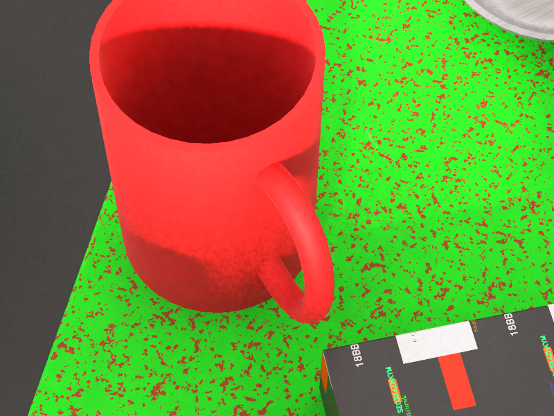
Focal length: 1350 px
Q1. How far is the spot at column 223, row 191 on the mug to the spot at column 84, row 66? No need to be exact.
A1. ~123 centimetres

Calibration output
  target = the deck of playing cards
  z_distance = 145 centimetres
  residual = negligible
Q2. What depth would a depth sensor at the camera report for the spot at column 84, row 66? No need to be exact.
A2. ~164 centimetres

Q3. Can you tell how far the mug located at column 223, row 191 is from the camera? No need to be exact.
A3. ~43 centimetres

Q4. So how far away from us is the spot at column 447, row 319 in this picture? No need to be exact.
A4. ~51 centimetres

